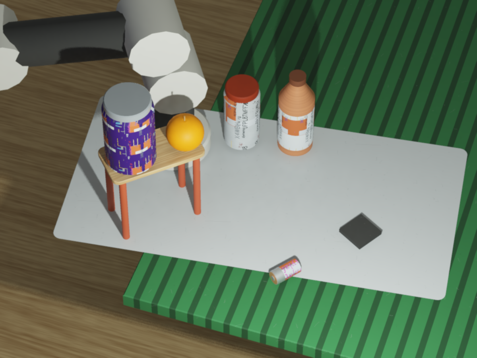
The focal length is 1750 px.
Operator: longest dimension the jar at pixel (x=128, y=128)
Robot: 0.16 meters
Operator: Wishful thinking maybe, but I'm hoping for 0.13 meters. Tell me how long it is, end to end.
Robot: 0.16 meters
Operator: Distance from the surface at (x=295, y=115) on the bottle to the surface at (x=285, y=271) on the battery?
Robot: 0.29 meters
